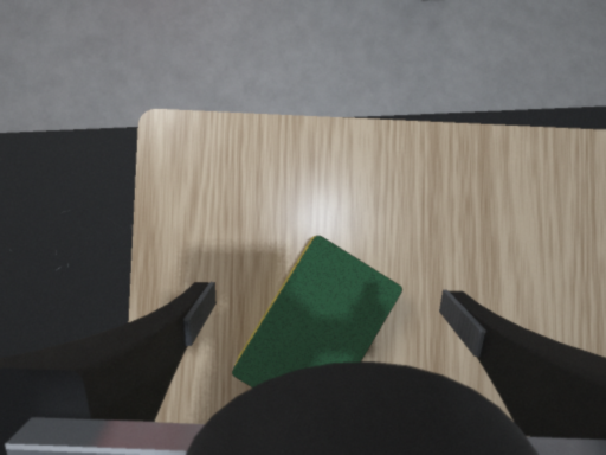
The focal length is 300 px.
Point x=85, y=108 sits 104.5 centimetres from the camera.
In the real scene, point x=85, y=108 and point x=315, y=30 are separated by 86.6 centimetres, point to point.
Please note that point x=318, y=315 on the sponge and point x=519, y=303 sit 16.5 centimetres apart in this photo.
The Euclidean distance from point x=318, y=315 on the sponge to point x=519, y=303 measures 16.5 centimetres.
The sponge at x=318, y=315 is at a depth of 20.2 centimetres.
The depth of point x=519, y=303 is 23.8 centimetres.
